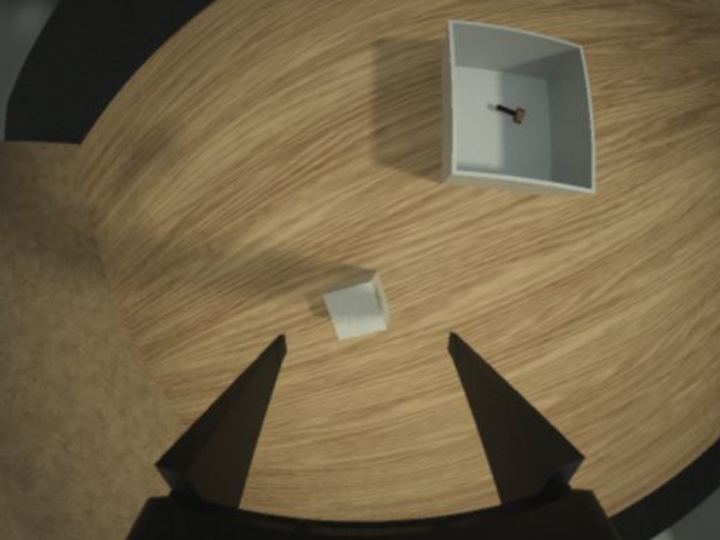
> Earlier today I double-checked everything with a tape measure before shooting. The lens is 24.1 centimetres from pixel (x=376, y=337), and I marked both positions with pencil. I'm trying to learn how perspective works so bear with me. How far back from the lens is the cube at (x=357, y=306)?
Depth: 20 centimetres.
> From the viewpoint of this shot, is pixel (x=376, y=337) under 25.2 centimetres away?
yes
